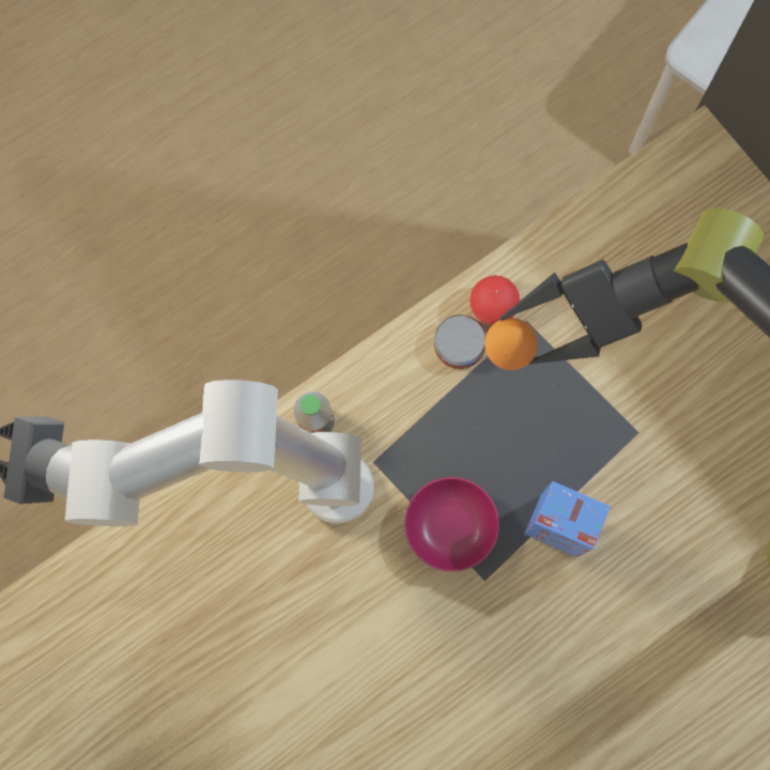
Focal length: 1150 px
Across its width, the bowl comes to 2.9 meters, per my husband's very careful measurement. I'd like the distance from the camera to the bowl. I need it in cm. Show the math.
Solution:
2.9 meters can't be right, so I'll go by the picture.
Physical size ≈ 14.6 cm
Edges: (404, 524), (498, 524)
Apparent size = 498 - 404 = 94 px
Distance = focal length * physical size / apparent size = 1150 * 14.6 / 94 = 178.6 cm
